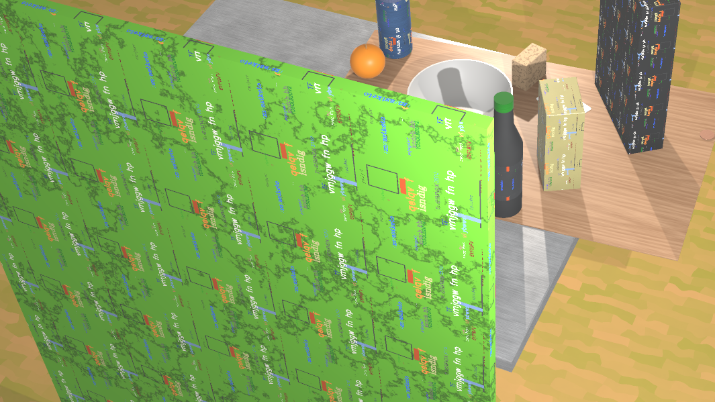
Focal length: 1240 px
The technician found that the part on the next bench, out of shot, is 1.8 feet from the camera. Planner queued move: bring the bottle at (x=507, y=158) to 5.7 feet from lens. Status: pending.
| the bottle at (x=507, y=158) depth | 6.3 feet |
